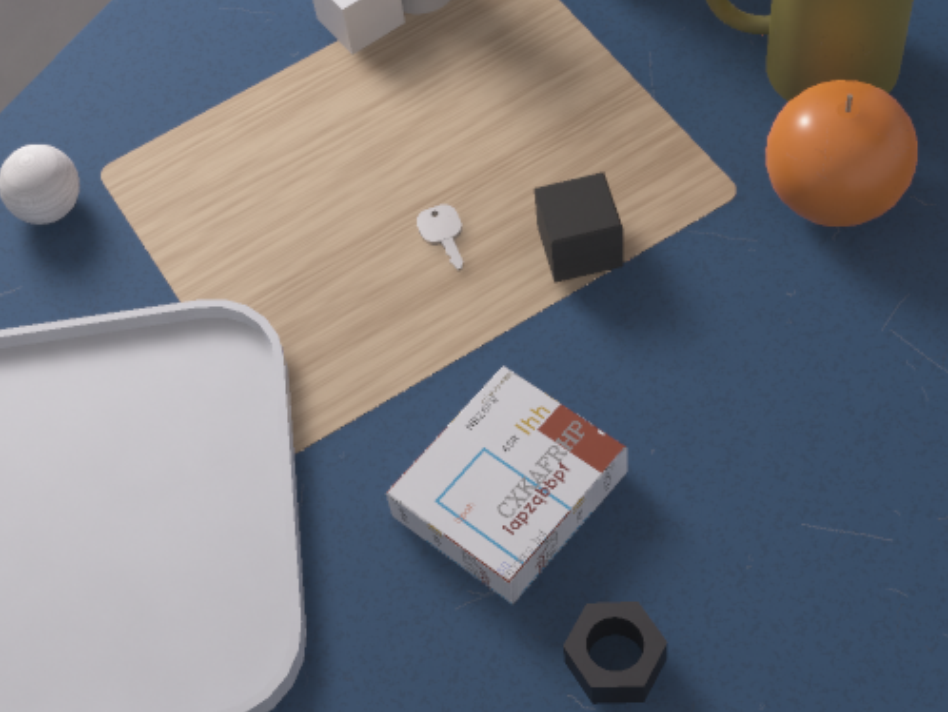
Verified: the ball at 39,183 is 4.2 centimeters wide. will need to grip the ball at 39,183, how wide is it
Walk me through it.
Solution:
Real size ~ 4.2 cm (your figure)
There's nothing to calculate: the width is 4.2 cm.
